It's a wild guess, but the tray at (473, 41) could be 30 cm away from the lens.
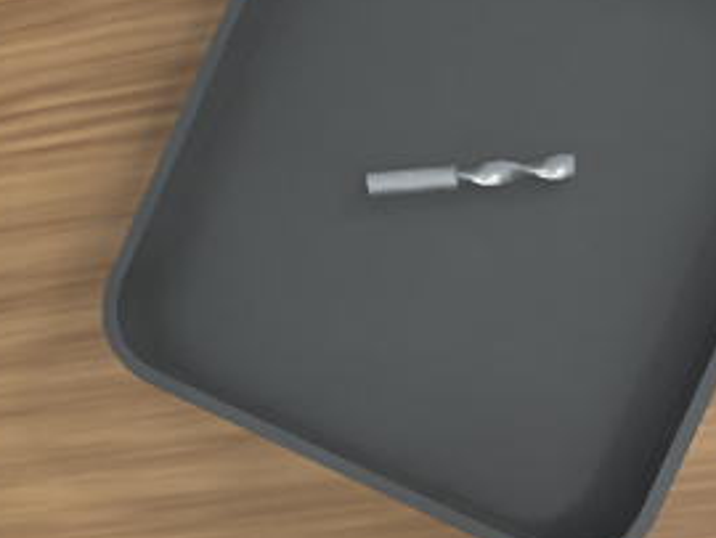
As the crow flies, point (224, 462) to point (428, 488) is 7 cm.
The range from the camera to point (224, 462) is 35 cm.
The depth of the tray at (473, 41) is 35 cm.
